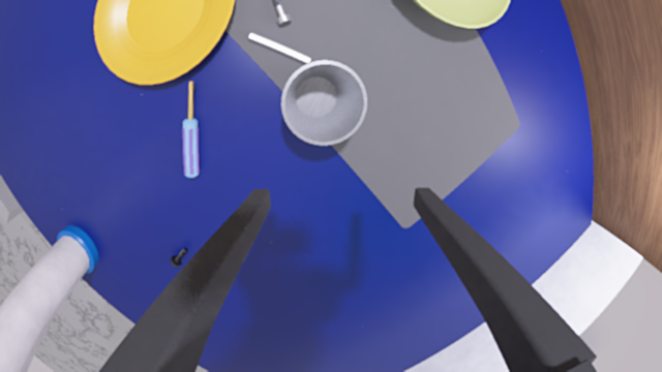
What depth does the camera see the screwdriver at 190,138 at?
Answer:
Estimated at 283 millimeters.
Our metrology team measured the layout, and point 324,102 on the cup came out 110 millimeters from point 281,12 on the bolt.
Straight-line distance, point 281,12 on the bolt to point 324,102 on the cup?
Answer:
Straight line: 110 millimeters.
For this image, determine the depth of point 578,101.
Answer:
It's 345 millimeters away.
